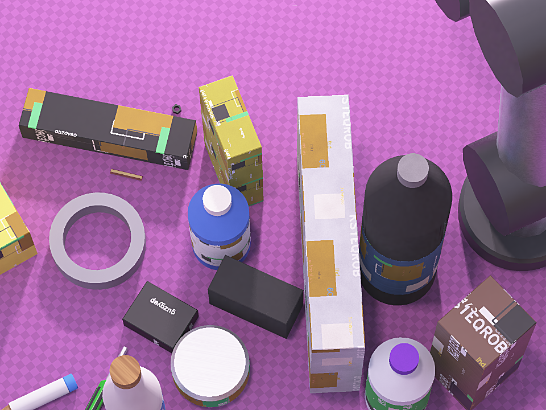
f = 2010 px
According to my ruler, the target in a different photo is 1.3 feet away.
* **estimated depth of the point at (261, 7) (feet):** 7.7
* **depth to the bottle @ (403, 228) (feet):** 6.5
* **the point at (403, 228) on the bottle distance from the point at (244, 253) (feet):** 0.9
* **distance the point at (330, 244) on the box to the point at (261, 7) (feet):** 1.3
